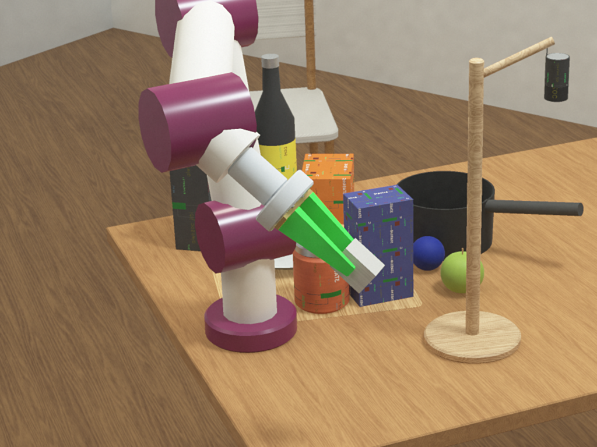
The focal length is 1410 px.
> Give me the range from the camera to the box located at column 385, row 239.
~2.17 m
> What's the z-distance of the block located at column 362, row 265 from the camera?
~1.75 m
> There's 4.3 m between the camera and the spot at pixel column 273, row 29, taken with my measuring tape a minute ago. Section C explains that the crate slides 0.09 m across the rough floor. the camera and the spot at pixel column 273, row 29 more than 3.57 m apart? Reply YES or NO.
YES
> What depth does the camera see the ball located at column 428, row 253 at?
~2.3 m
